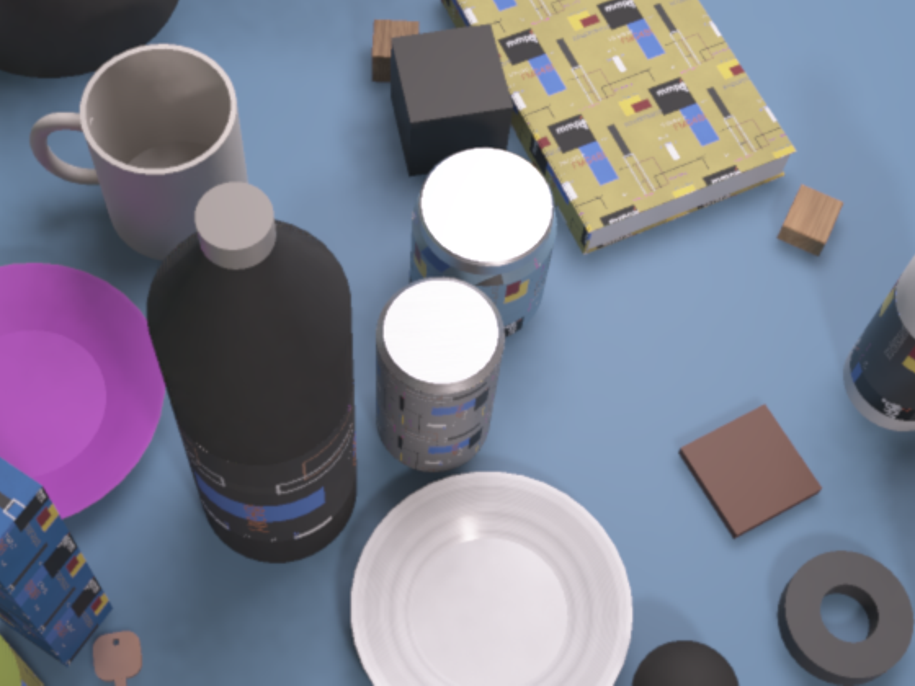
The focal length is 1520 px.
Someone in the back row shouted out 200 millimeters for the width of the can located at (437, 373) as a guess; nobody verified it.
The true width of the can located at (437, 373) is 63 millimeters.
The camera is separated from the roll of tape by 830 millimeters.
